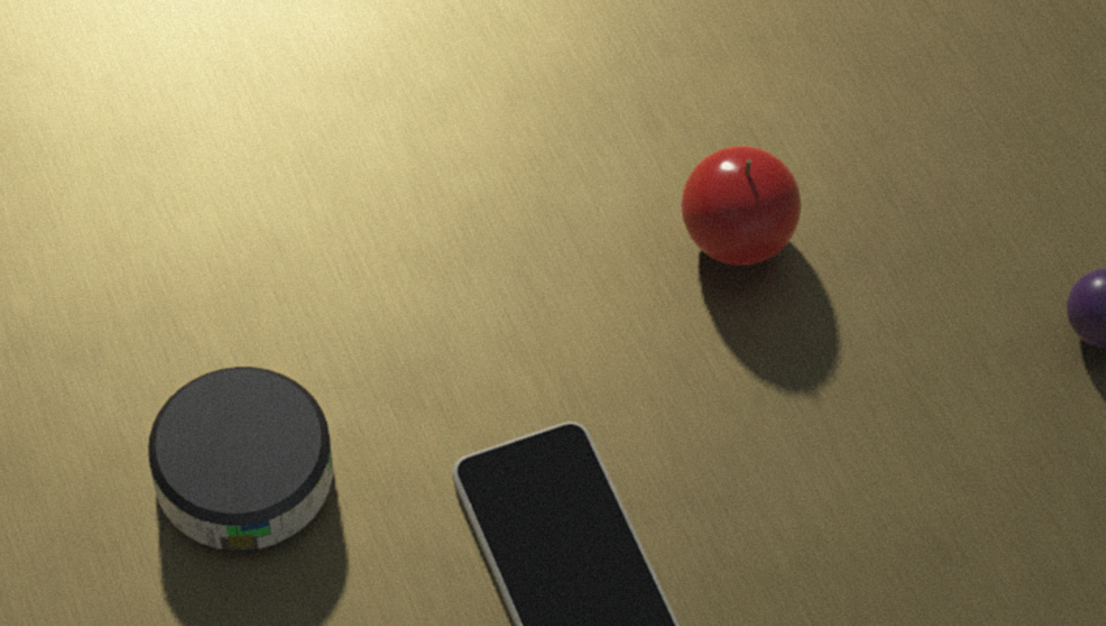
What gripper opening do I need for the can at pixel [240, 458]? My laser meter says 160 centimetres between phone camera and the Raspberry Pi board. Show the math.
Distance ~ 108.8 cm
Opposite edges: (151, 471), (331, 446)
Size in the image = sqrt((331 - 151)**2 + (471 - 446)**2) = 182 px
Focal length ~ 2340 px
Physical size = distance * size in the image / focal length = 108.8 * 182 / 2340 = 8.5 cm
